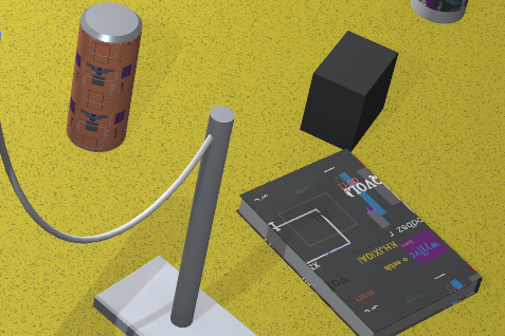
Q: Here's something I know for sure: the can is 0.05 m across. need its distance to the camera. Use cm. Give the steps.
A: Actual size ≈ 5.0 cm (given)
Edge pixels: (73, 73), (134, 81)
Size in pixels = √((134 - 73)² + (81 - 73)²) = 62 px
Focal length ≈ 1850 px
Depth = focal length × actual size / size in pixels = 1850 × 5.0 / 62 = 149.2 cm
